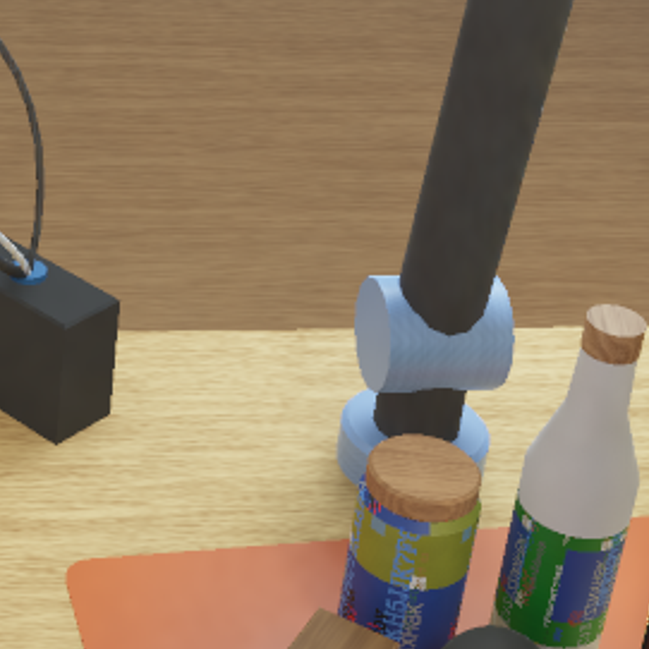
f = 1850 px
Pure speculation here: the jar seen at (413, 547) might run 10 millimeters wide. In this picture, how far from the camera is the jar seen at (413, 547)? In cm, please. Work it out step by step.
Actual span ≈ 6.3 cm
Edge pixels: (349, 542), (467, 566)
Span in the image = sqrt((467 - 349)^2 + (566 - 542)^2) = 120 px
Depth = focal length * actual span / span in the image = 1850 * 6.3 / 120 = 97.1 cm
